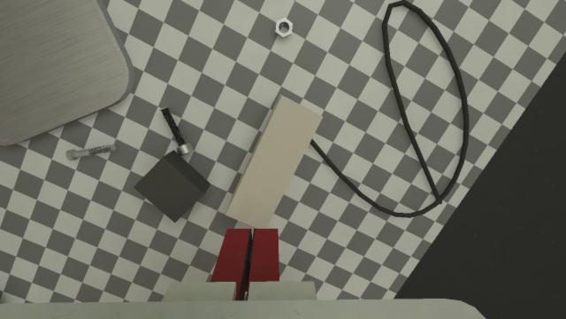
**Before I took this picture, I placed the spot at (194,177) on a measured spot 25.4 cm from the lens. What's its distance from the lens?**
25.4 cm

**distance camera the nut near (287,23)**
23.6 cm

